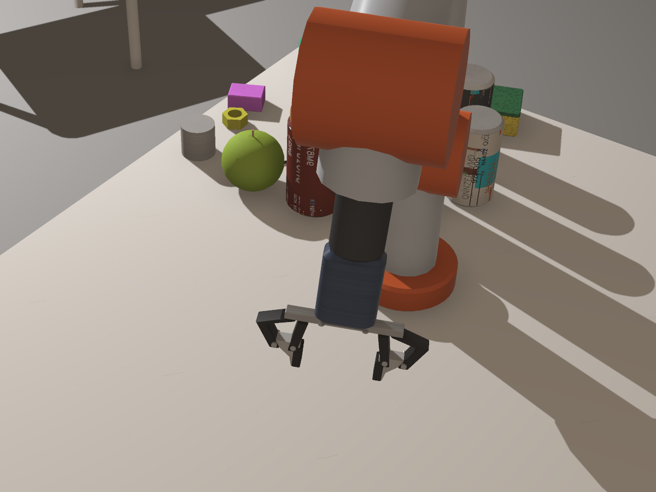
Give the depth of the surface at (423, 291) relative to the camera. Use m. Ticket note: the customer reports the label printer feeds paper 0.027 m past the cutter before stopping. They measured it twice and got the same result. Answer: approximately 1.314 m
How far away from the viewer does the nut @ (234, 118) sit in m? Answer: approximately 1.611 m
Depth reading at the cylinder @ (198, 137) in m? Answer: approximately 1.53 m
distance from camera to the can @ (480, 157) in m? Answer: approximately 1.443 m
